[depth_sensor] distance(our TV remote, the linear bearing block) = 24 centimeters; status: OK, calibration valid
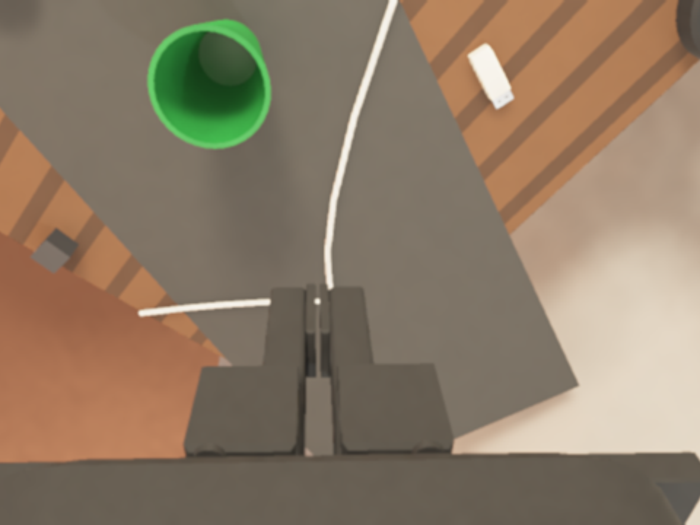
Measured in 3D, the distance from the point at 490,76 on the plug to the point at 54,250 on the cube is 37 centimeters.
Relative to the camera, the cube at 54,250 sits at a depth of 44 centimeters.
